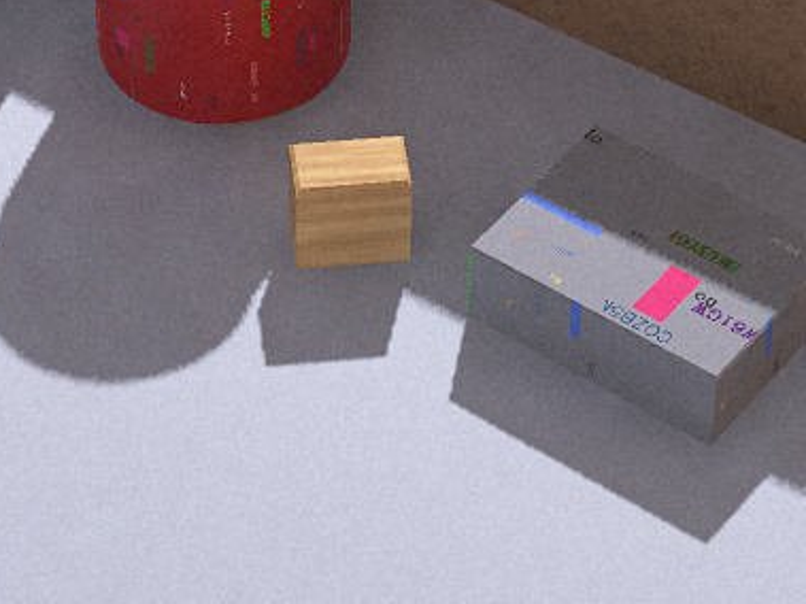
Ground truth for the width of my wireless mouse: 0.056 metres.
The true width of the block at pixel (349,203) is 0.037 metres.
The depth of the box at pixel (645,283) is 1.079 metres.
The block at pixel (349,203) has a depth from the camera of 1.111 metres.
